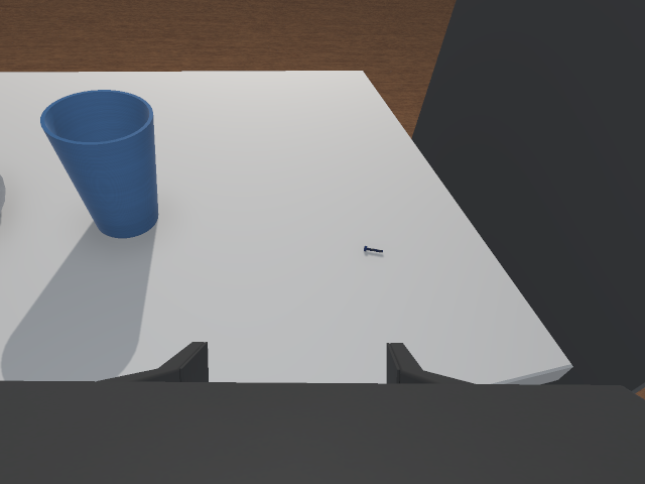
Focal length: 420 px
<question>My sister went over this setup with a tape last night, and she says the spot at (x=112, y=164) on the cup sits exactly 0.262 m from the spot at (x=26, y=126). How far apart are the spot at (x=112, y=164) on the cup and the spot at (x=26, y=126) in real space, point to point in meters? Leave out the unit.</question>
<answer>0.262</answer>
